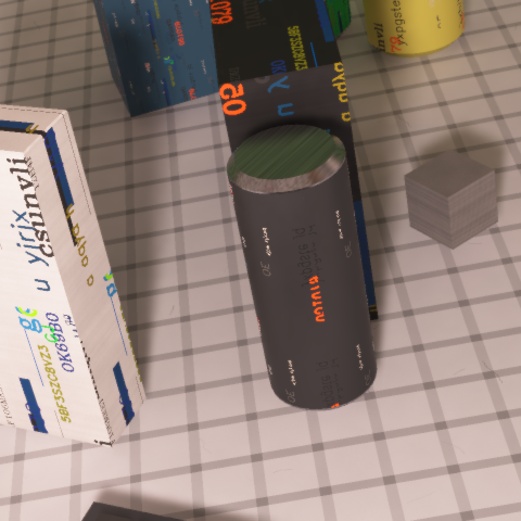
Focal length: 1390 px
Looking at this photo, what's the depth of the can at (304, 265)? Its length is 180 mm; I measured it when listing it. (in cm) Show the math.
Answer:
Real span = 18.0 cm (as stated)
Edges: (280, 125), (323, 409)
Apparent span = sqrt((323 - 280)^2 + (409 - 125)^2) = 287 px
Depth = focal length * real span / apparent span = 1390 * 18.0 / 287 = 87.2 cm
